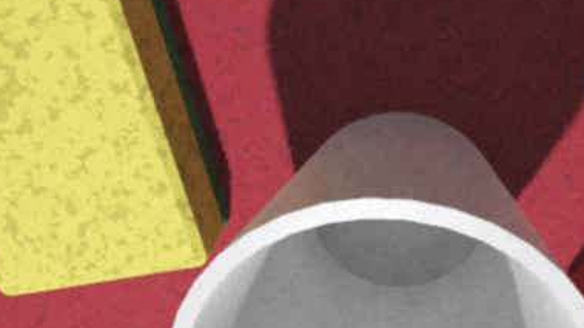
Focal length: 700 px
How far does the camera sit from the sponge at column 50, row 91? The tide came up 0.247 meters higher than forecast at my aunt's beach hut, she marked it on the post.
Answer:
0.162 meters
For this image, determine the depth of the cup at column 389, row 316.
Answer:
0.182 meters
